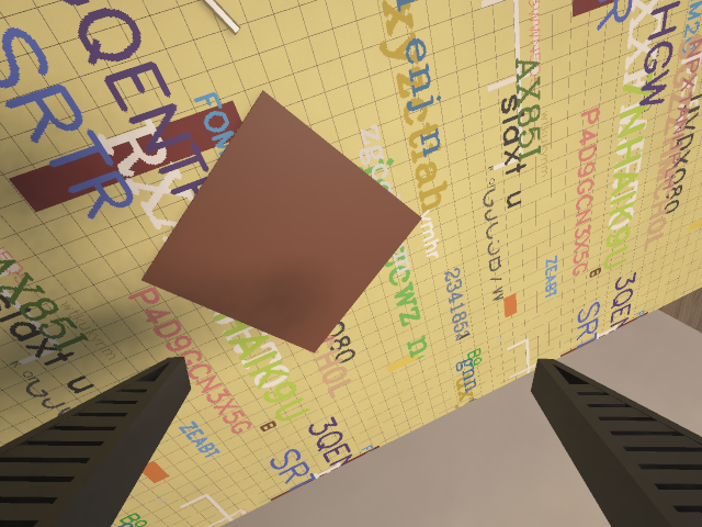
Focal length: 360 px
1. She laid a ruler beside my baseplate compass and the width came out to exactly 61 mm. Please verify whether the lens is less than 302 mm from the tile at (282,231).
Yes.
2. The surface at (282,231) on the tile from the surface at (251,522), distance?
375 mm.
